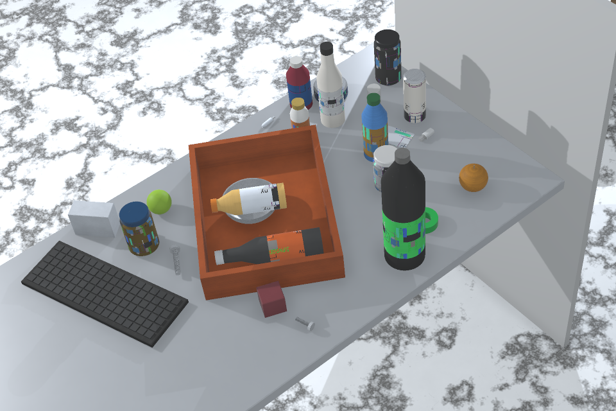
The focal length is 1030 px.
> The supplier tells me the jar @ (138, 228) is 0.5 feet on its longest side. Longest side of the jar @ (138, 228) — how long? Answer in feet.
0.5 feet.
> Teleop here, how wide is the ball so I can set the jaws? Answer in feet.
0.2 feet.
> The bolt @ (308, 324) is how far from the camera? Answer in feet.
8.5 feet.
